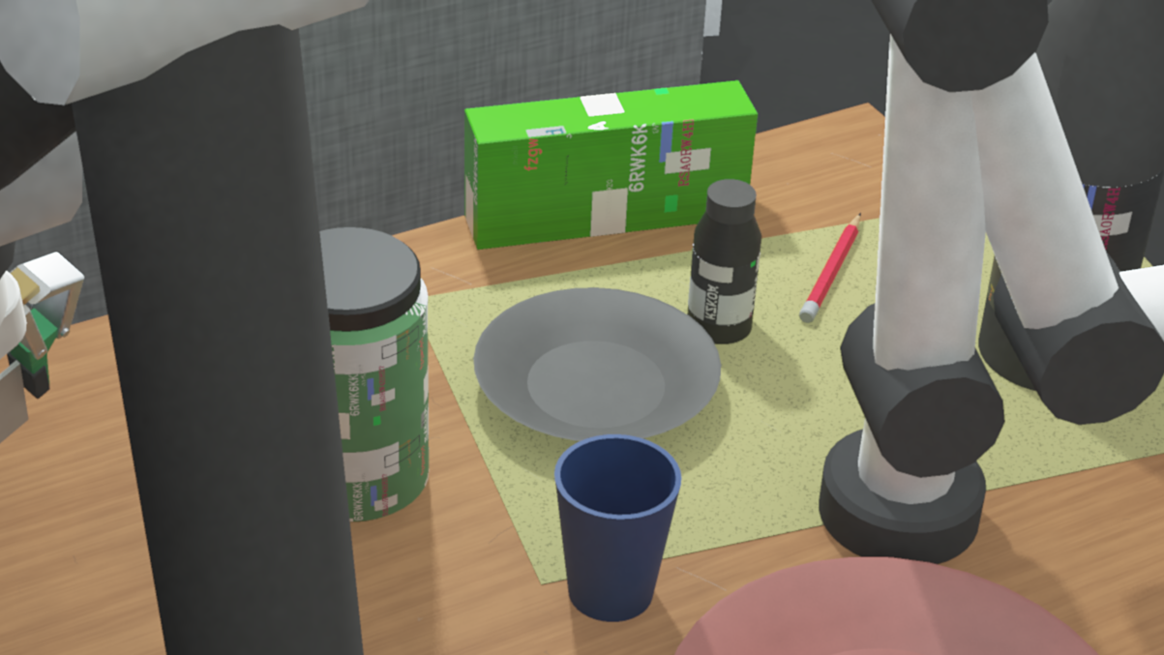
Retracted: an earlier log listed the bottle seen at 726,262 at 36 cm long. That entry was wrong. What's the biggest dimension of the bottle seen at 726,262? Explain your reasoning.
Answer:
Distance from the camera: about 137.2 cm
Opposite edges: (717, 344), (733, 180)
Size in pixels = sqrt((733 - 717)^2 + (344 - 180)^2) = 165 px
Focal length: about 2200 px
Actual size = distance from the camera * size in pixels / focal length = 137.2 * 165 / 2200 = 10.3 cm
